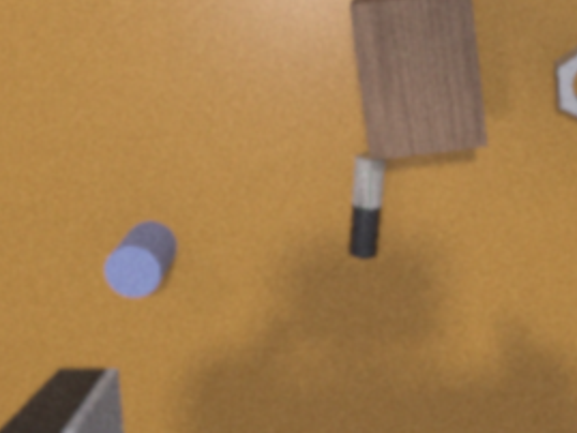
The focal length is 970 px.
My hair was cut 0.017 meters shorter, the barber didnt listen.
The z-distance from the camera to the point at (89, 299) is 0.513 meters.
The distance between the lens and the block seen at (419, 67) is 0.39 meters.
